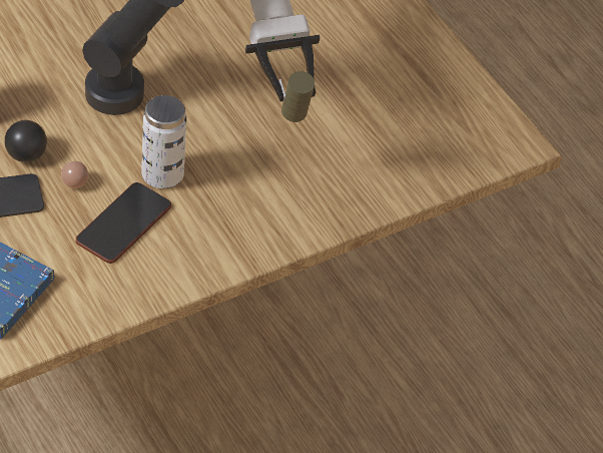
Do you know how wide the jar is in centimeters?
6 centimeters
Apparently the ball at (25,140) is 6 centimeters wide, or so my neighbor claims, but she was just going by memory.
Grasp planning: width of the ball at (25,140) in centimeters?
7 centimeters
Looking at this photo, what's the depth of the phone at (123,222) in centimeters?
323 centimeters
